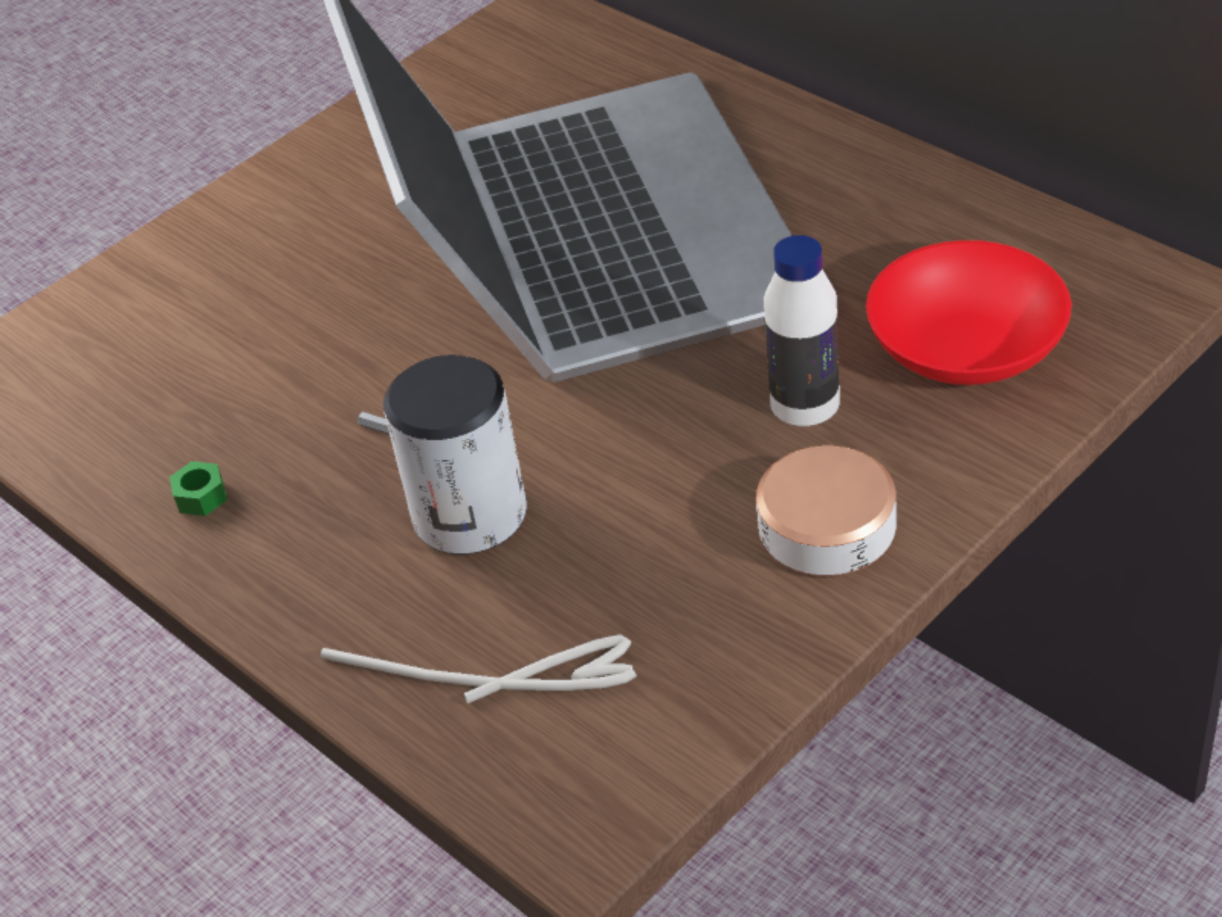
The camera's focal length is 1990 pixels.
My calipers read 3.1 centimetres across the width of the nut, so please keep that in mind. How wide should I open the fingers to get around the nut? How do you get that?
True span = 3.1 cm (given)
So the width is 3.1 cm.
